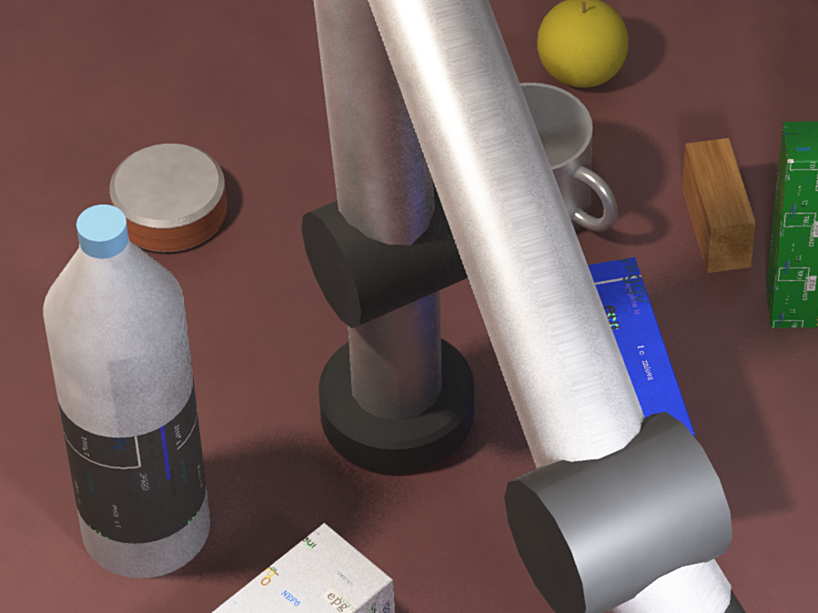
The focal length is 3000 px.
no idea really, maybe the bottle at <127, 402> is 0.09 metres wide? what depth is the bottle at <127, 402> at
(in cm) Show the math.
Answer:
Actual size ≈ 8.7 cm
Edges: (58, 402), (193, 379)
Size in pixels = √((193 - 58)² + (402 - 379)²) = 137 px
Depth = focal length · actual size / size in pixels = 3000 · 8.7 / 137 = 190.5 cm
